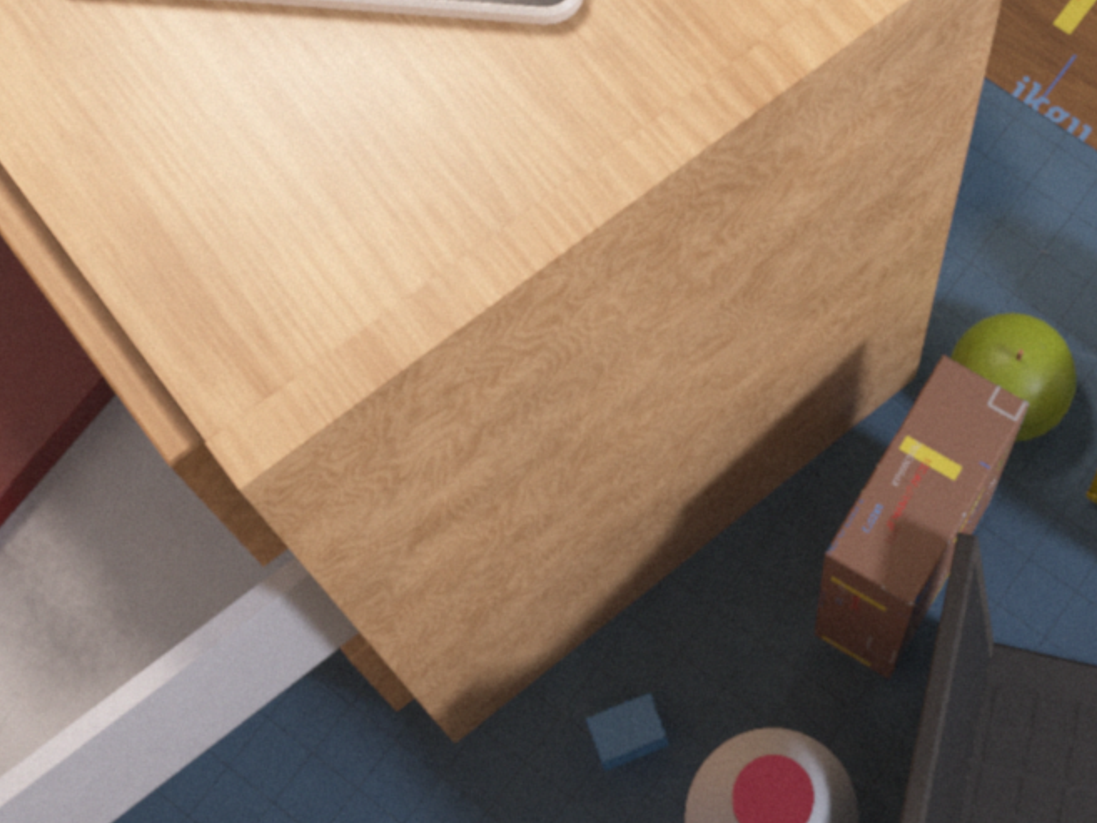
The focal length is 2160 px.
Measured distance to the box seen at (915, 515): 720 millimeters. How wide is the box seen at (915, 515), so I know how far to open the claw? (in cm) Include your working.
Depth ≈ 72.0 cm (your figure)
Edges: (866, 488), (954, 538)
Size in pixels = √((954 - 866)² + (538 - 488)²) = 101 px
Physical size = depth × size in pixels / focal length = 72.0 × 101 / 2160 = 3.4 cm
